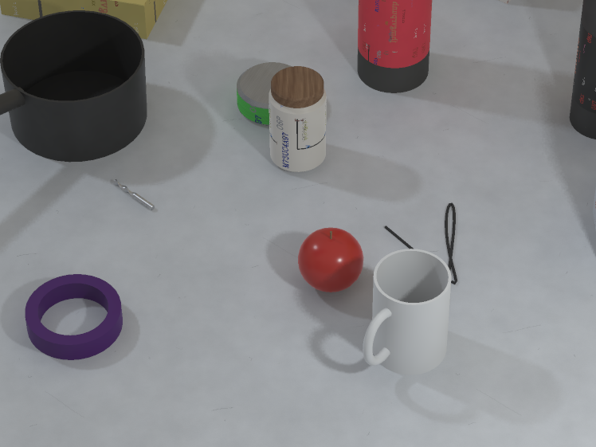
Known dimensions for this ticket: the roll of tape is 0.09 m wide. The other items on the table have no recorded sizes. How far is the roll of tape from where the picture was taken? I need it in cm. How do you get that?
Actual size = 9.0 cm (as stated)
Opposite edges: (26, 323), (121, 310)
Size in pixels = √((121 - 26)² + (323 - 310)²) = 96 px
Focal length ≈ 1930 px
Depth = focal length × actual size / size in pixels = 1930 × 9.0 / 96 = 180.9 cm
